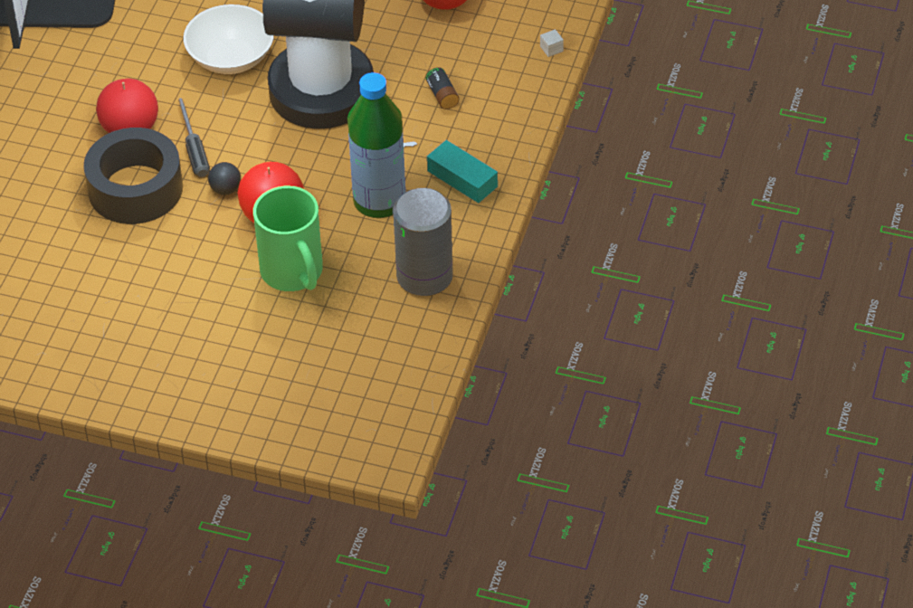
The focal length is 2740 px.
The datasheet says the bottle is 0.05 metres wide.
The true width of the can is 0.05 metres.
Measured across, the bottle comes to 0.05 metres.
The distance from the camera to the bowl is 2.79 metres.
